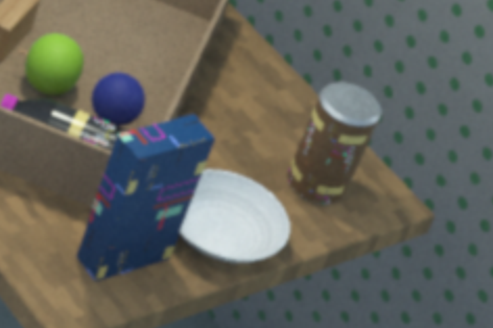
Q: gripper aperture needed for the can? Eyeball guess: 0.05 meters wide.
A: Roughly 0.06 meters
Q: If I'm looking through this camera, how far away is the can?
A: Roughly 2.17 meters
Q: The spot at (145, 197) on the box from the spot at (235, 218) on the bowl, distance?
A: Roughly 0.2 meters
